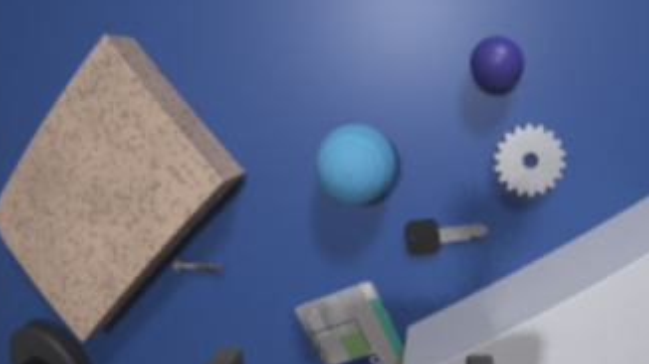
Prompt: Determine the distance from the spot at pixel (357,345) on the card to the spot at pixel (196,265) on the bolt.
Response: 4.5 inches

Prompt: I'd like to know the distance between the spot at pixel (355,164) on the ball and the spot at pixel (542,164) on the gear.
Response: 4.1 inches

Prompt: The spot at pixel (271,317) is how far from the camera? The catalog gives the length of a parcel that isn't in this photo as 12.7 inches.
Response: 12.7 inches

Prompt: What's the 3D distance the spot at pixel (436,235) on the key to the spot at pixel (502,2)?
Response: 5.4 inches

